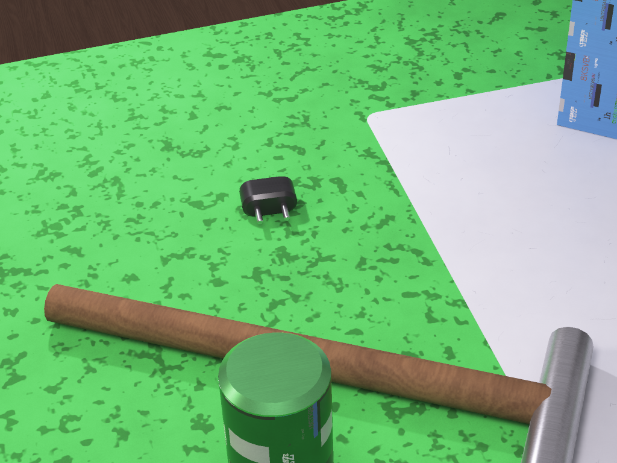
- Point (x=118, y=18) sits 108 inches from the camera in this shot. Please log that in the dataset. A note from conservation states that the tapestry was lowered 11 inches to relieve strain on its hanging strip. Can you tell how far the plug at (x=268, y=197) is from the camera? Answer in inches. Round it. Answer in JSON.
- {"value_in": 36}
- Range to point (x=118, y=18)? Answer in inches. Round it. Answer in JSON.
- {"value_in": 108}
